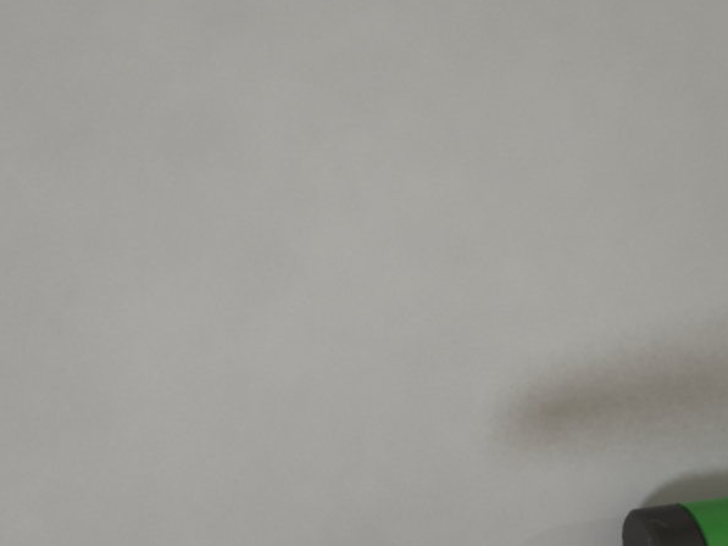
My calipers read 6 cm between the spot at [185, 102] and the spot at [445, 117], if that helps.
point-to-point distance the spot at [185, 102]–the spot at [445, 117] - 6 cm
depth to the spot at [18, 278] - 15.2 cm
